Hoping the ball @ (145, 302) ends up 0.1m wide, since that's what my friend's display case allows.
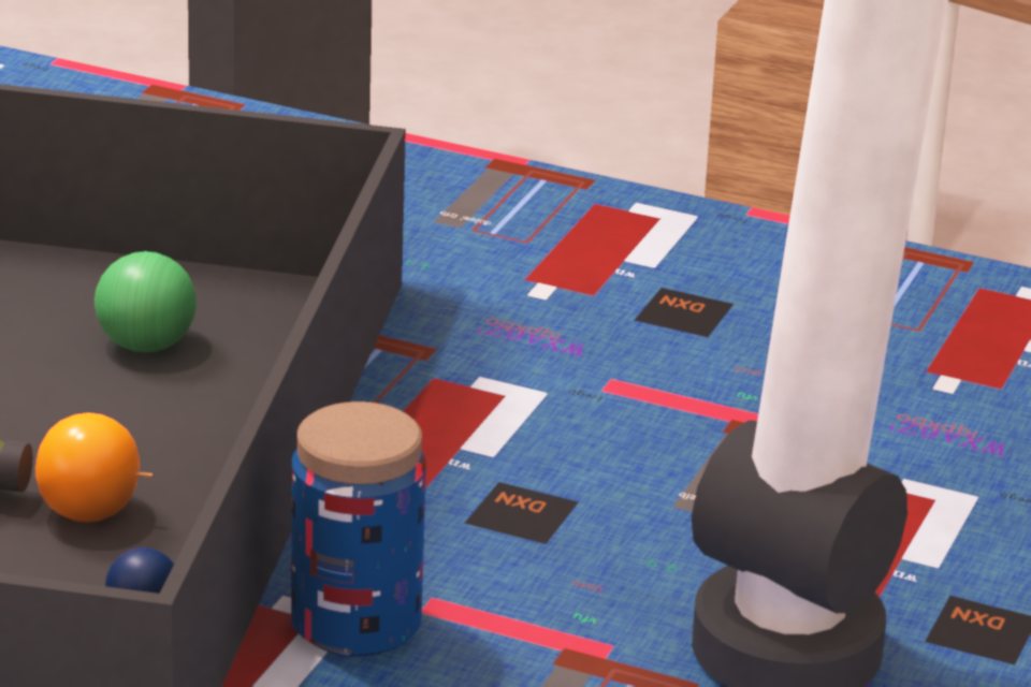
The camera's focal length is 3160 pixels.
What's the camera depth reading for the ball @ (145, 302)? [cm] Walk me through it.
Actual size ≈ 6.6 cm
Opposite edges: (95, 302), (195, 302)
Size in pixels = 195 − 95 = 100 px
Distance = focal length × actual size / size in pixels = 3160 × 6.6 / 100 = 208.6 cm
